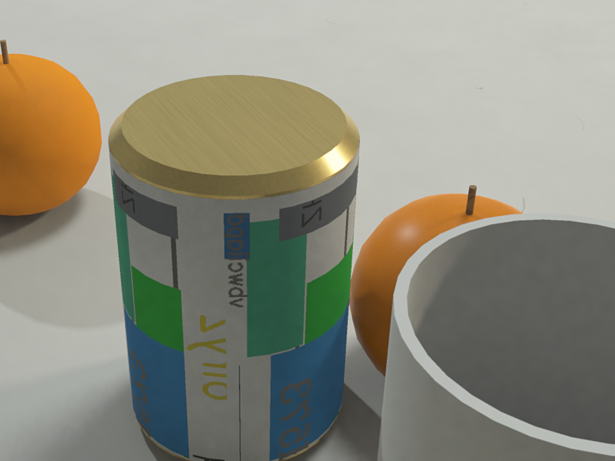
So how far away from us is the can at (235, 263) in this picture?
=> 26.7 centimetres.
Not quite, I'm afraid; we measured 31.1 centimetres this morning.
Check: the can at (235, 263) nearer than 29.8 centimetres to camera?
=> No.
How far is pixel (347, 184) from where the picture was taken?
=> 32.3 centimetres.
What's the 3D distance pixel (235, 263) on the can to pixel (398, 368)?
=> 8.5 centimetres.
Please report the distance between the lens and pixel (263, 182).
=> 30 centimetres.
